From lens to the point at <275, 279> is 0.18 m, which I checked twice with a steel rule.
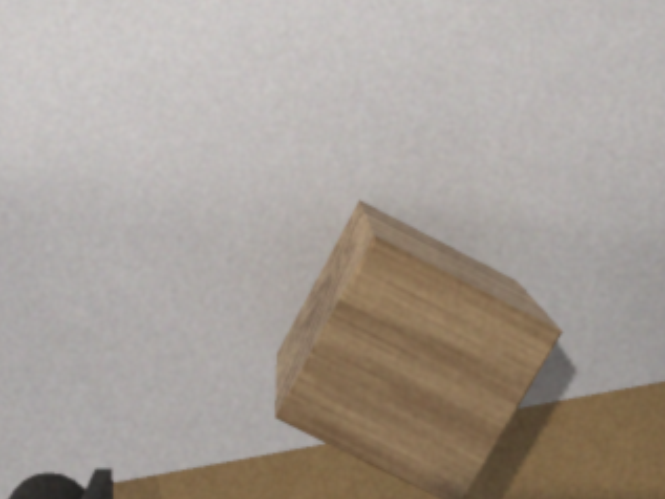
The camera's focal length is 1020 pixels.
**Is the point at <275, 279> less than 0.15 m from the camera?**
no

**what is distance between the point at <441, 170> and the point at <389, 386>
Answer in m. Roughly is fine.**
approximately 0.04 m

